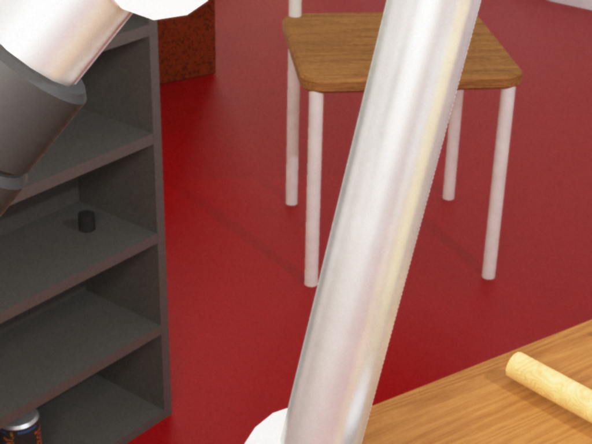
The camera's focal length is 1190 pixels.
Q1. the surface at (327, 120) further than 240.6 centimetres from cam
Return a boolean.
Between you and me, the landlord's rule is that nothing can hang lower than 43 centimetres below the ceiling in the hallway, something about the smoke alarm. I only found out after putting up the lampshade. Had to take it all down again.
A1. true

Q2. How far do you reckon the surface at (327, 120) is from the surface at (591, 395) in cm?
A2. Straight line: 233.6 centimetres.

